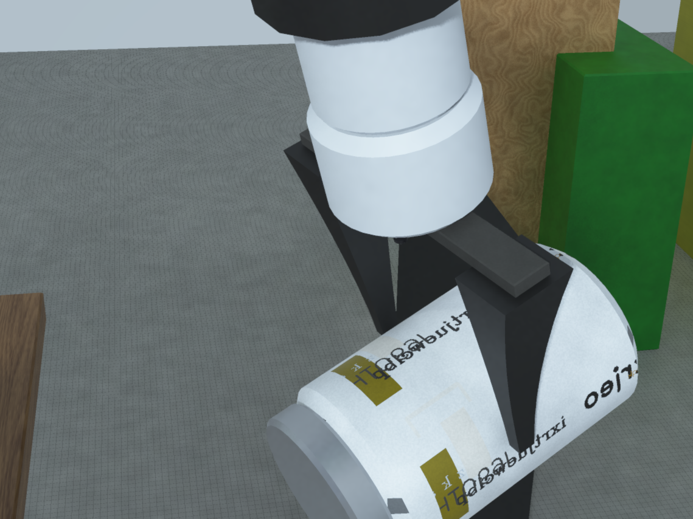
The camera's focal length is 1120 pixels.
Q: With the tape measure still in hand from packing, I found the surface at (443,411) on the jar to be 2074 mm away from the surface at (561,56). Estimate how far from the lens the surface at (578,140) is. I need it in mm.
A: ~2322 mm
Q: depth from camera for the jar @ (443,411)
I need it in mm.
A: ~410 mm
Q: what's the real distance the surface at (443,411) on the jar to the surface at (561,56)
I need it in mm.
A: 2074 mm
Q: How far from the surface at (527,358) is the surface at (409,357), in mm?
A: ~62 mm
